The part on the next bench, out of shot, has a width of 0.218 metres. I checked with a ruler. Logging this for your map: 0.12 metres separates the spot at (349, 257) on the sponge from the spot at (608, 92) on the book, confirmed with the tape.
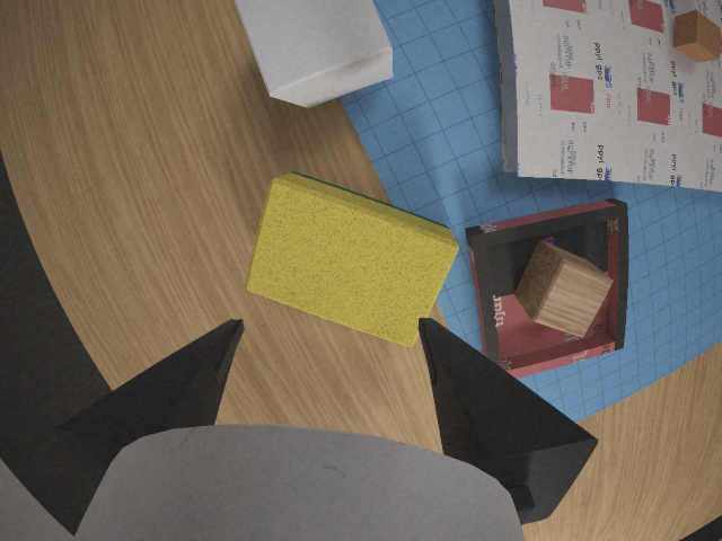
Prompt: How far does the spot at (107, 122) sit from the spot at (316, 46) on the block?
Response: About 0.135 metres.

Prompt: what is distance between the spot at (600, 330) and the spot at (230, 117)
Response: About 0.206 metres.

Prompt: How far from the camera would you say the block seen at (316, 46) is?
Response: About 0.087 metres.

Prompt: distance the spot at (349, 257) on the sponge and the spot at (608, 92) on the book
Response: 0.12 metres.

